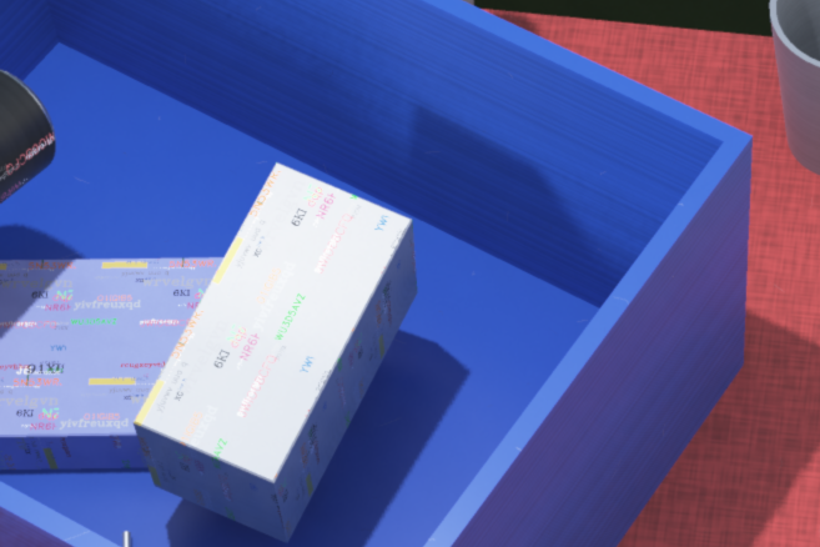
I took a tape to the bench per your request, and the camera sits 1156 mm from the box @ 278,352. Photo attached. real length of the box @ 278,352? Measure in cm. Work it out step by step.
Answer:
Distance: about 115.6 cm (from the question)
Opposite edges: (198, 505), (358, 197)
Span in the image = sqrt((358 - 198)^2 + (505 - 197)^2) = 347 px
Focal length: about 2680 px
Physical span = distance * span in the image / focal length = 115.6 * 347 / 2680 = 15.0 cm
